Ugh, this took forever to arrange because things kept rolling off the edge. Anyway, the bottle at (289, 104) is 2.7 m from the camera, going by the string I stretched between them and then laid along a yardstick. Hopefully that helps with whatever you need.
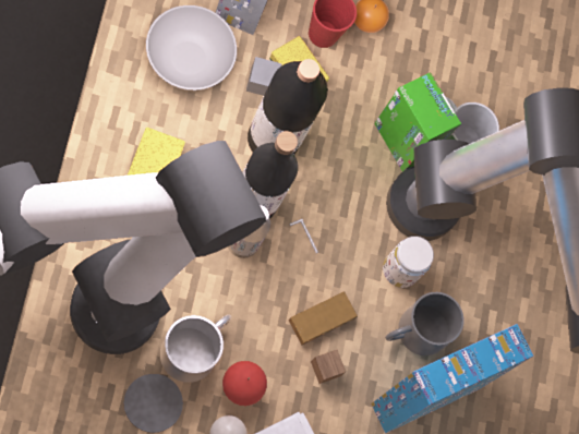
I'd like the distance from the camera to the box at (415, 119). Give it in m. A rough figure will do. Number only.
2.8

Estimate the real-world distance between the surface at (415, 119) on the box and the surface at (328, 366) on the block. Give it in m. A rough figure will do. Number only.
0.5

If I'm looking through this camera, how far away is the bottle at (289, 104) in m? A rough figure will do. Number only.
2.7

